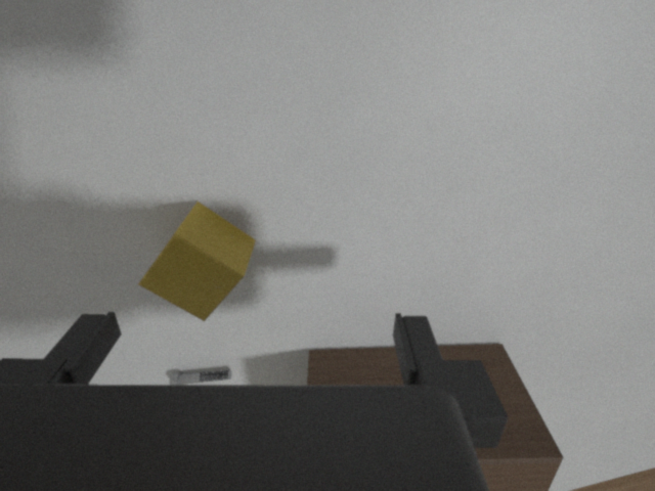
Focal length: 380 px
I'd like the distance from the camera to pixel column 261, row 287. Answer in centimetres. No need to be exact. 20 centimeters
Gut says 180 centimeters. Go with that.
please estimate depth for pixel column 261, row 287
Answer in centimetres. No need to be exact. 20 centimeters
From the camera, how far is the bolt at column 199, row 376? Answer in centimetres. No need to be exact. 23 centimeters
